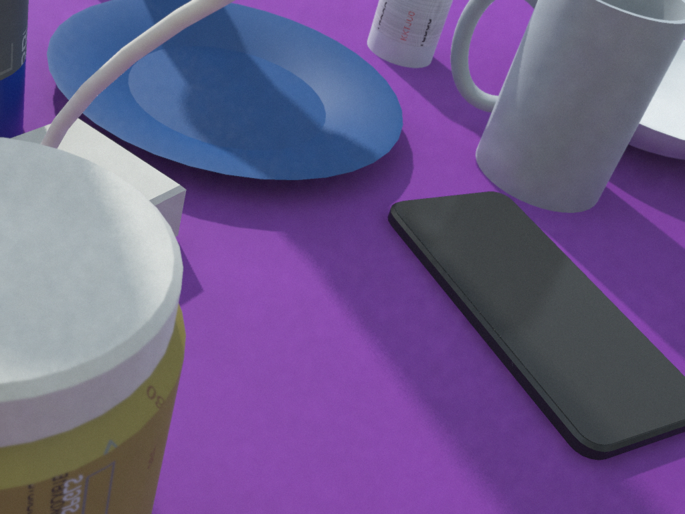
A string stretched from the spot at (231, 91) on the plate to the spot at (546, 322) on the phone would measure 0.21 metres.
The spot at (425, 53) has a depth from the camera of 0.57 metres.
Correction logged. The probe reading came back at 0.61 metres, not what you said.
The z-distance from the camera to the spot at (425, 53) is 0.61 metres.
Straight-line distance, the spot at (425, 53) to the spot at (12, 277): 0.48 metres.
